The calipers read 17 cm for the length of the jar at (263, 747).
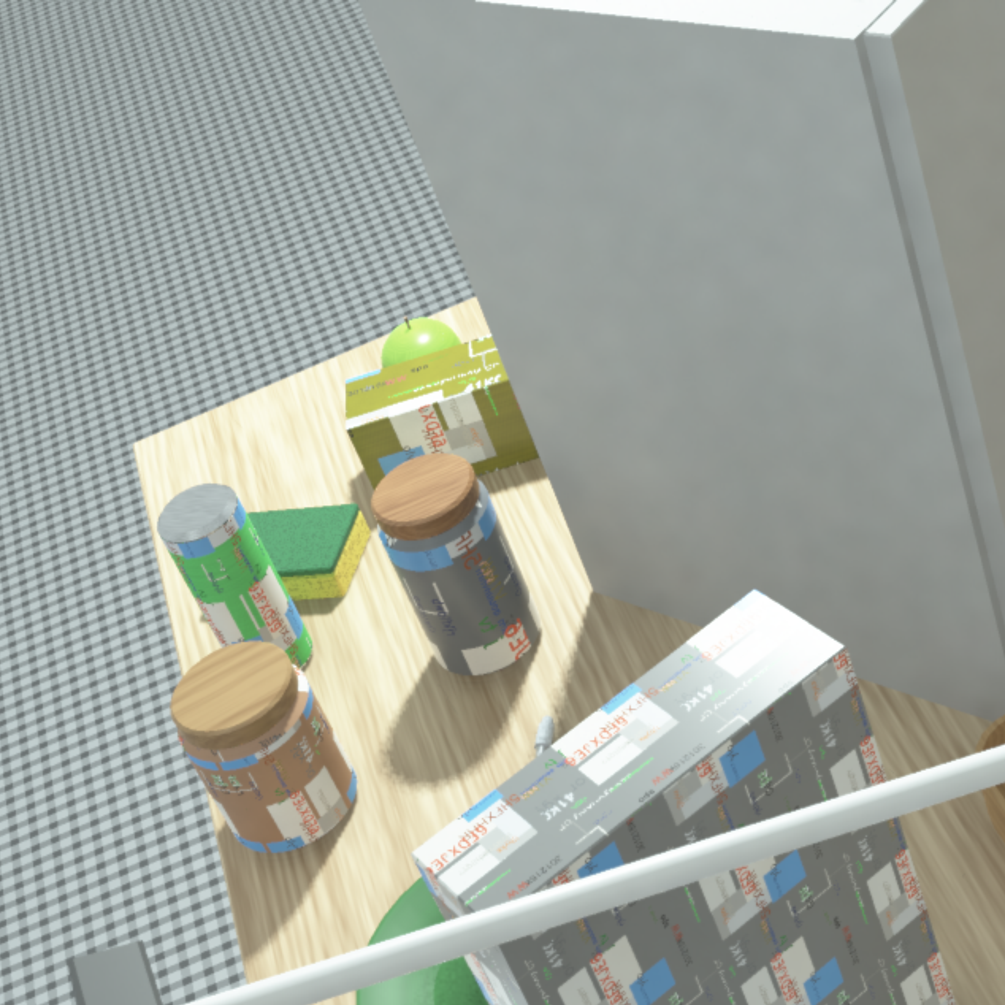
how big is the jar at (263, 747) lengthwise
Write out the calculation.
Real size = 17.0 cm (given)
There's nothing to calculate: the length is 17.0 cm.
